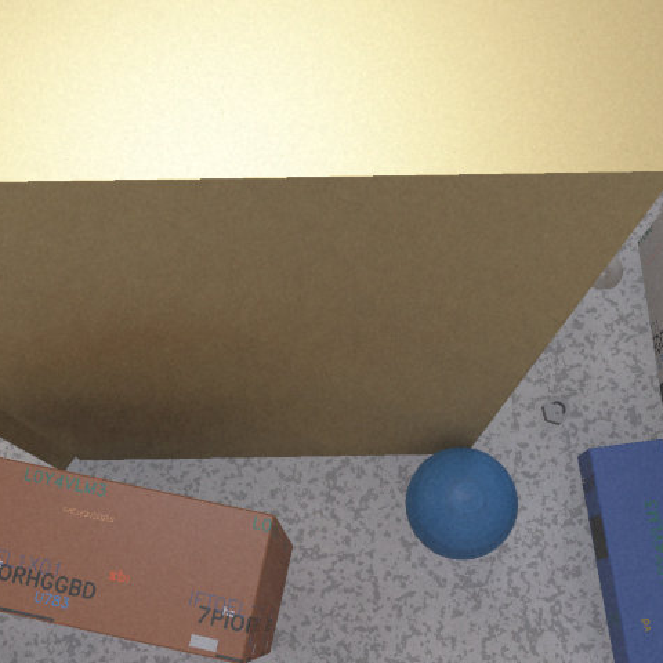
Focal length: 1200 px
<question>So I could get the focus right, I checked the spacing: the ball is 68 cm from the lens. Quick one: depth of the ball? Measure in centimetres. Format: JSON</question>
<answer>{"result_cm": 68}</answer>
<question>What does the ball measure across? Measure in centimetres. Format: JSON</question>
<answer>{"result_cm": 6.4}</answer>
